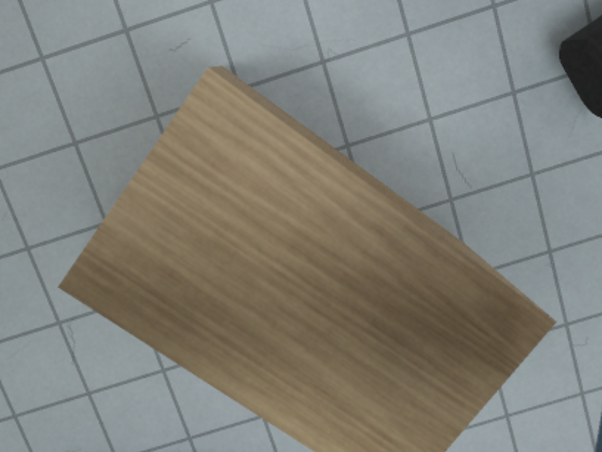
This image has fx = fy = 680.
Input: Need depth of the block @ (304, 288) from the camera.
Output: 13.4 cm
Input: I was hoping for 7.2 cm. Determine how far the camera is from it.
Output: 13.4 cm
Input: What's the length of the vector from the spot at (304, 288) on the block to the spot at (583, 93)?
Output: 10.4 cm
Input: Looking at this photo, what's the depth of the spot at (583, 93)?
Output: 18.7 cm
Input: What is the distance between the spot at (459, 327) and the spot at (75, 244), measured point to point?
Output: 11.1 cm
